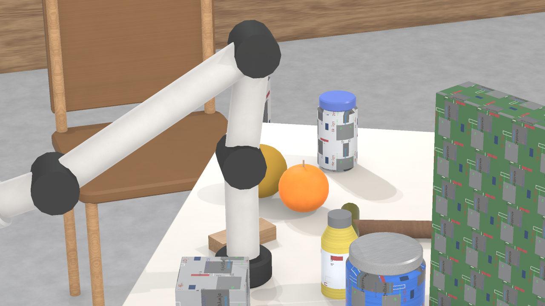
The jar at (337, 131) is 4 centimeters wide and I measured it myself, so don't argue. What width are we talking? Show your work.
True span = 4.0 cm (your figure)
Answer: 4.0 cm
